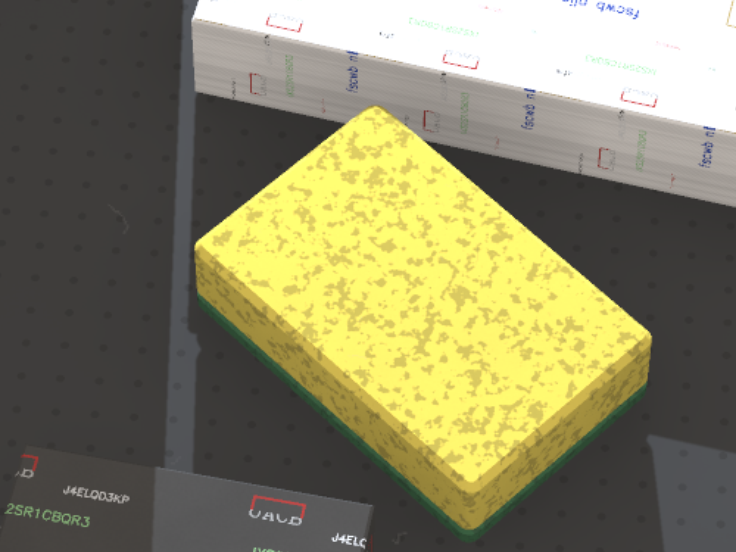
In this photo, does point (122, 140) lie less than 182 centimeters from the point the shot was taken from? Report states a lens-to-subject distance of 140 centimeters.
yes
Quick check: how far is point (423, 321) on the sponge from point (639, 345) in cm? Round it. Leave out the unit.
7
